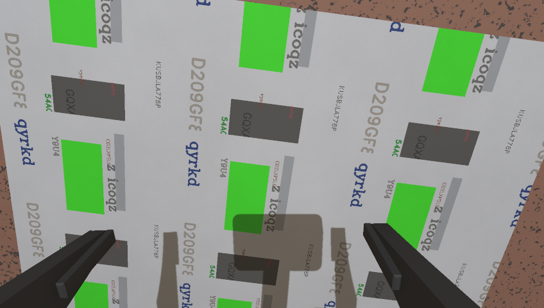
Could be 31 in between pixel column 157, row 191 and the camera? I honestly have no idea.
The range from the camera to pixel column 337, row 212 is 7 in.
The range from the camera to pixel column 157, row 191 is 7 in.
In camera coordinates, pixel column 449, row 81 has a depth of 6 in.
